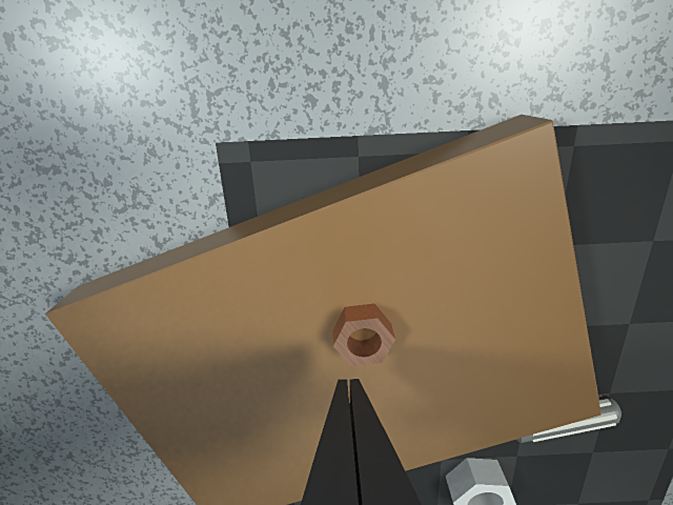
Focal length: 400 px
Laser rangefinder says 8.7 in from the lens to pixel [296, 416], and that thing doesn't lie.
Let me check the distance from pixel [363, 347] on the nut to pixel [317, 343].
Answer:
0.9 in.
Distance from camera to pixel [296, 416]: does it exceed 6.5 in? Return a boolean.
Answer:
True
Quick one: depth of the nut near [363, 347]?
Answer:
7.7 in.
